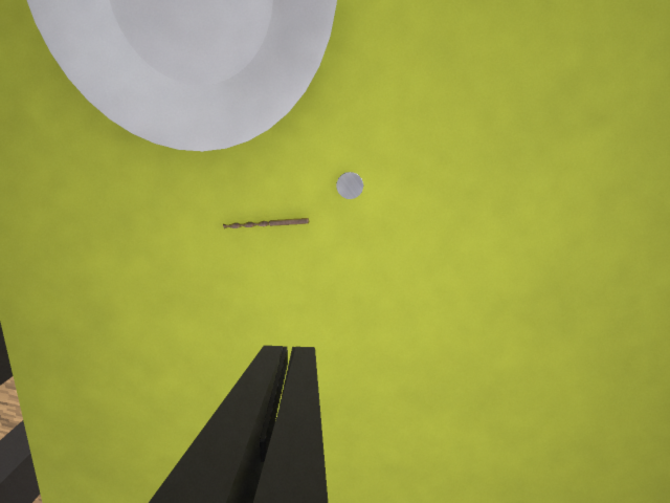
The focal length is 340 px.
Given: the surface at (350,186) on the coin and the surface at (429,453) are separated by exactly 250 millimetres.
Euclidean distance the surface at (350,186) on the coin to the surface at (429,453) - 250 millimetres
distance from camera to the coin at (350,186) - 222 millimetres
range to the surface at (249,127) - 199 millimetres
